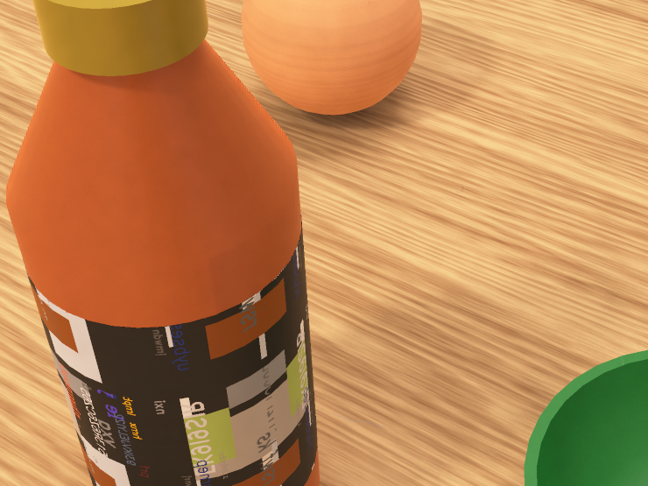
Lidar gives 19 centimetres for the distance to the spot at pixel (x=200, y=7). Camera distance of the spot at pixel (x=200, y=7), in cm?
Measured from the camera, the spot at pixel (x=200, y=7) is 19 centimeters away.

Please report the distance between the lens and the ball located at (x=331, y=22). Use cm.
Measured from the camera, the ball located at (x=331, y=22) is 36.3 centimeters away.

